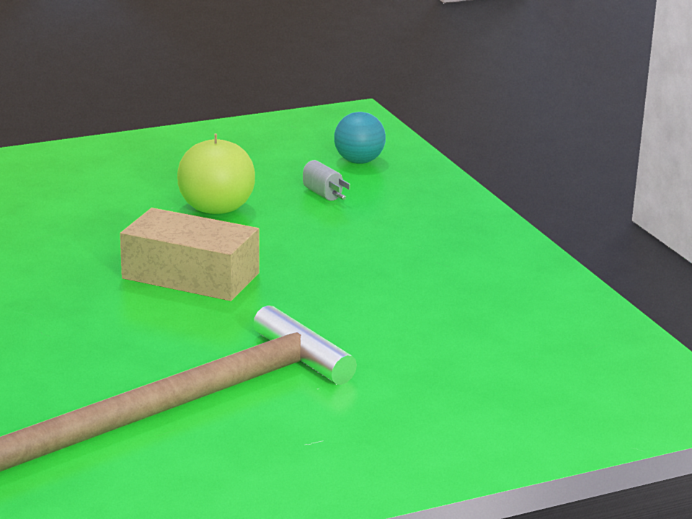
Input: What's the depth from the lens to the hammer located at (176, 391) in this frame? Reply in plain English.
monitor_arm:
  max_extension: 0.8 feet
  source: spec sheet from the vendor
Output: The range from the camera to the hammer located at (176, 391) is 4.2 feet.
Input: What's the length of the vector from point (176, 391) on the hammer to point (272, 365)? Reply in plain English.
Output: Going straight from point (176, 391) on the hammer to point (272, 365) covers 0.3 feet.
